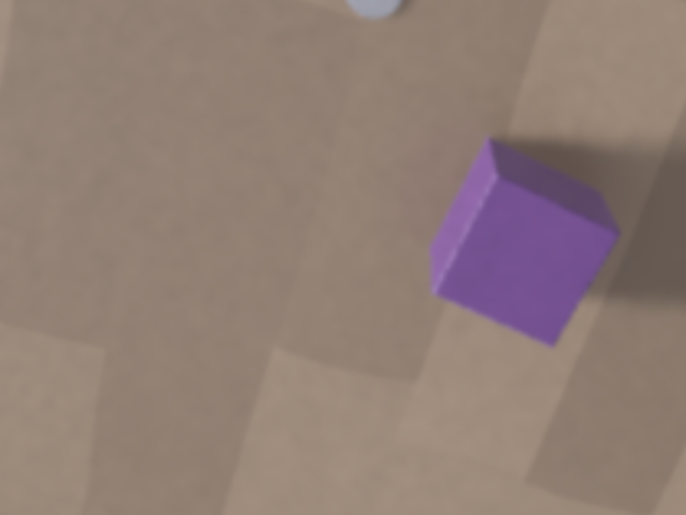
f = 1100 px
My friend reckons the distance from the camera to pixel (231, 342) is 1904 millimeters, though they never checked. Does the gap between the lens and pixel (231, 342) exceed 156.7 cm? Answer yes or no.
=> no
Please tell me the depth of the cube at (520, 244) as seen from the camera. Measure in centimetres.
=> 34.6 cm
